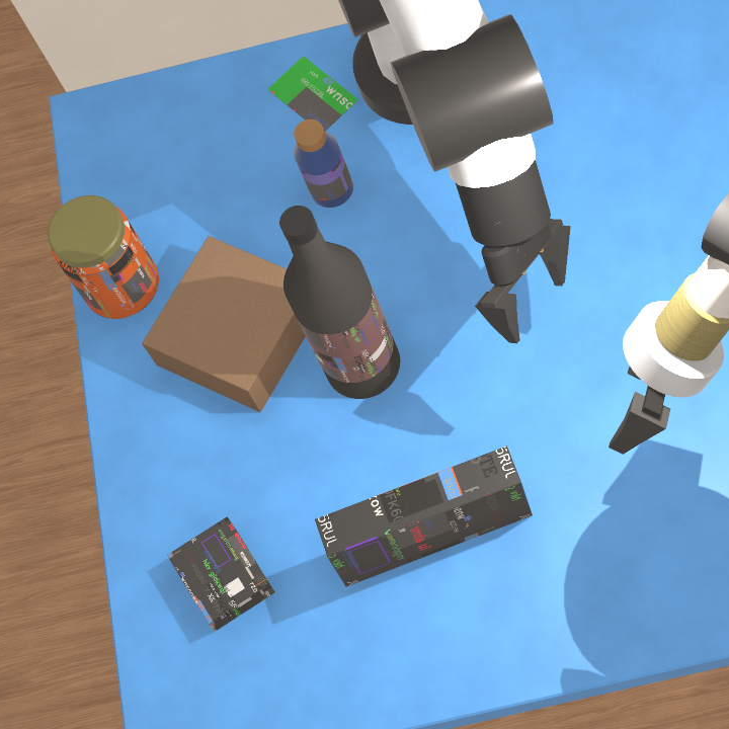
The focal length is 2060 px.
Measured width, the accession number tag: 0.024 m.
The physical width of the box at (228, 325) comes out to 0.14 m.
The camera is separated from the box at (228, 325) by 2.02 m.
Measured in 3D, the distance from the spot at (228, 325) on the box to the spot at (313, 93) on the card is 0.31 m.
